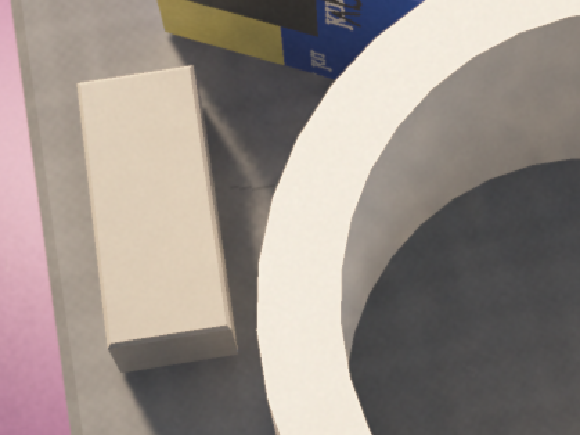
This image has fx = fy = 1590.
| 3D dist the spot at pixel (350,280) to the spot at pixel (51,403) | 93.2 cm. |
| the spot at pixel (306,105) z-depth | 24.7 cm. |
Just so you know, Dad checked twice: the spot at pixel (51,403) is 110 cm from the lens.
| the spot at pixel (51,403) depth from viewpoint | 110 cm. |
